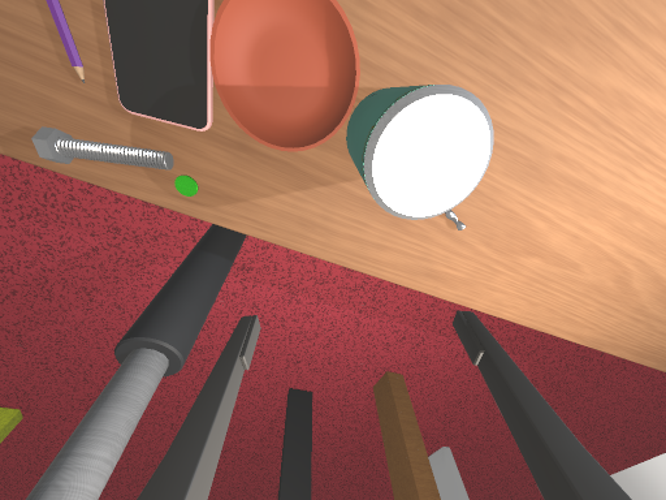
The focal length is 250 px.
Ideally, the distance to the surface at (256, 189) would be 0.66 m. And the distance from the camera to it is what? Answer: 0.255 m
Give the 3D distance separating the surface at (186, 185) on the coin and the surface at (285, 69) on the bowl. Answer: 0.141 m
